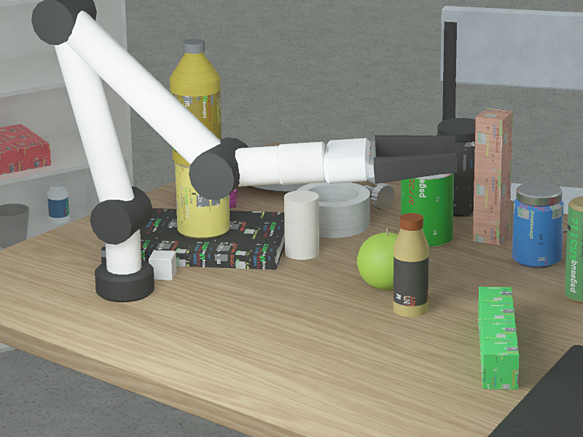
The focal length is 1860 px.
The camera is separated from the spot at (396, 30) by 7.03 meters.
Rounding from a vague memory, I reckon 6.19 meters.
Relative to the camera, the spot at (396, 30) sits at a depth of 7.03 meters.
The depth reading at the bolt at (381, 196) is 2.76 meters.
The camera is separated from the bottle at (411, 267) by 2.38 meters.
